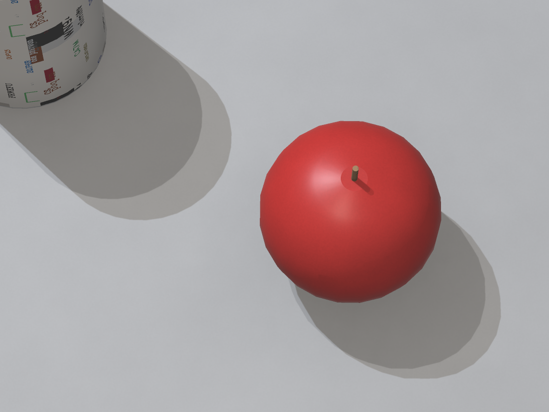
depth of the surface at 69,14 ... 0.835 meters
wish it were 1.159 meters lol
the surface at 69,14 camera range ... 0.835 meters
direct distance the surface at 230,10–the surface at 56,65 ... 0.096 meters
